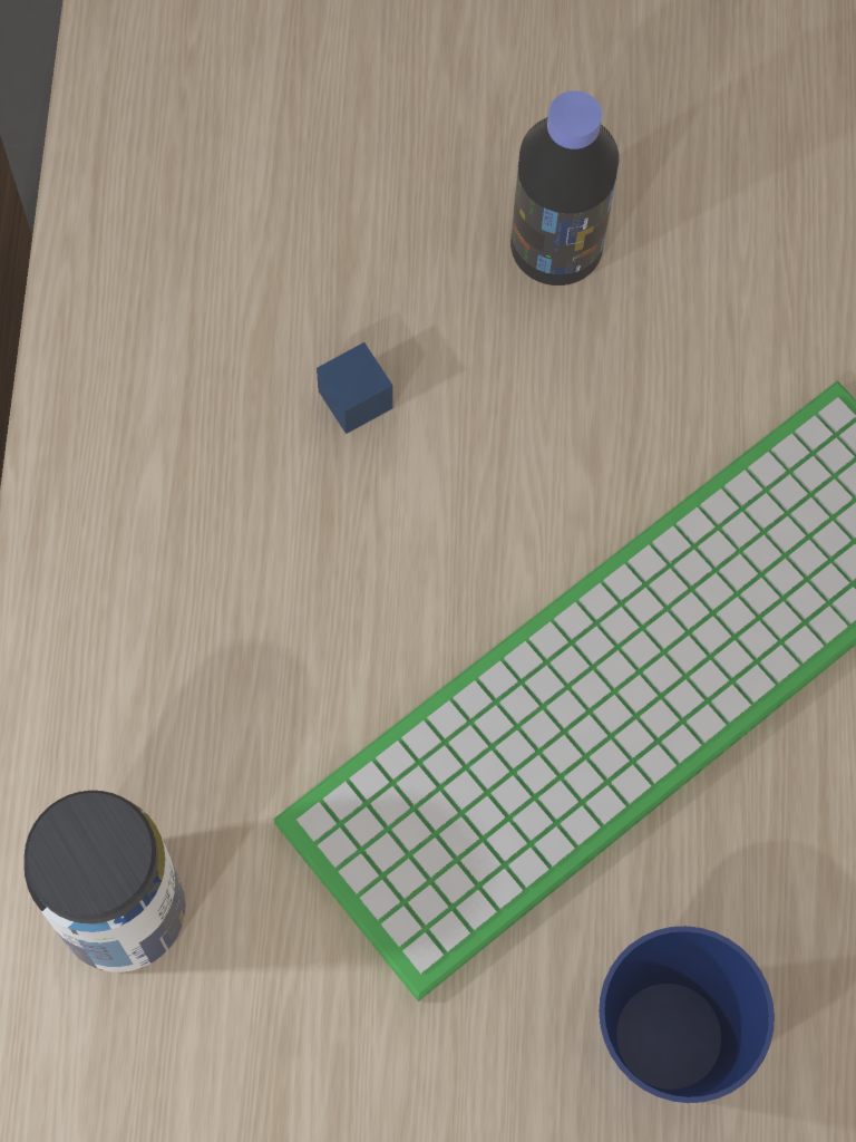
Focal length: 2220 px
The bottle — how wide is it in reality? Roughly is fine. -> approximately 6 centimeters
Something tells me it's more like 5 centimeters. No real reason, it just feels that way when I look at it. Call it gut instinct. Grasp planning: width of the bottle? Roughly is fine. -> approximately 6 centimeters
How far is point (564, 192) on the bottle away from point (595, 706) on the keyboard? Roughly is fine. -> approximately 30 centimeters
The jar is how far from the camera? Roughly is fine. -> approximately 111 centimeters
